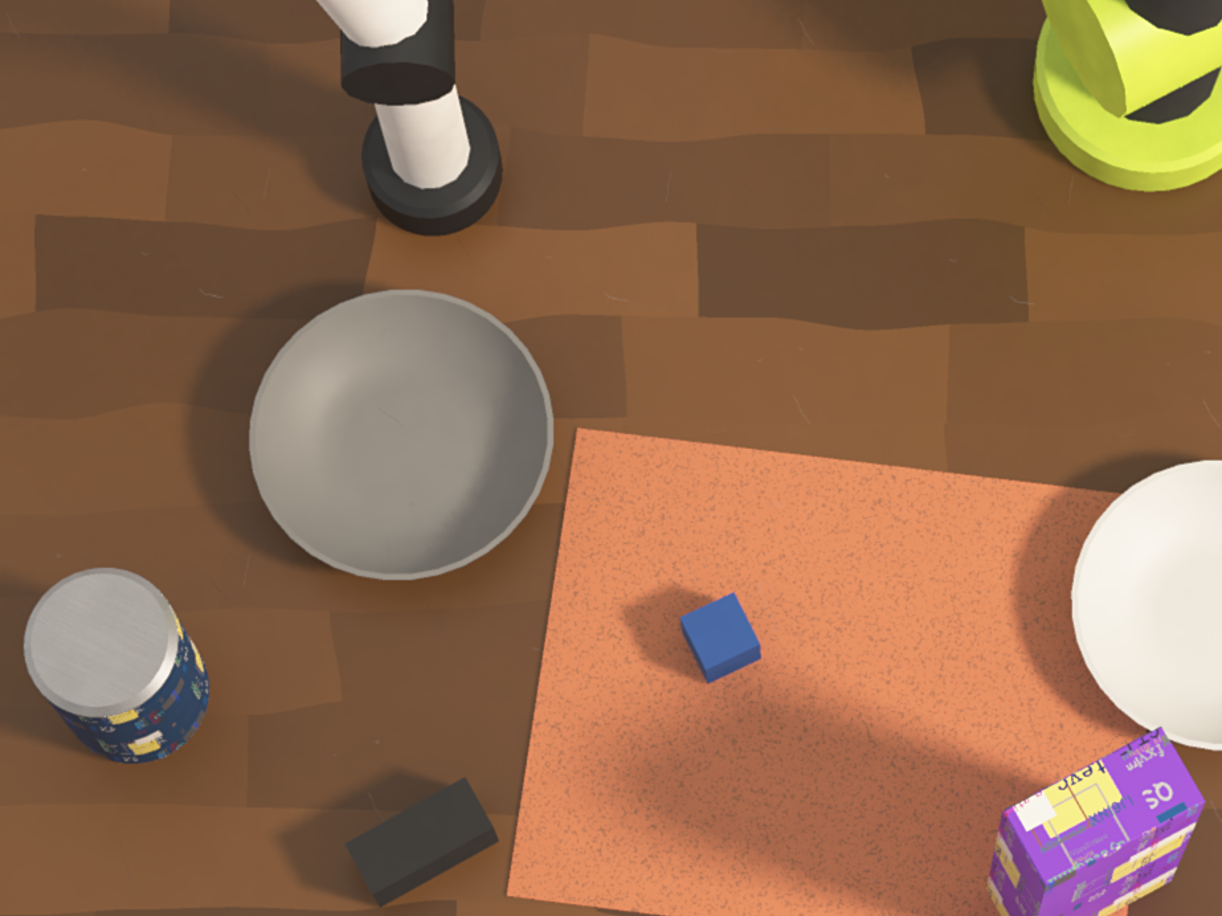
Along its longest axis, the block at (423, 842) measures 0.07 meters.
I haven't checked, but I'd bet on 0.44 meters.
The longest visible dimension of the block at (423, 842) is 0.07 meters.
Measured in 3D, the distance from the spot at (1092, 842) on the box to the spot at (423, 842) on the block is 0.36 meters.
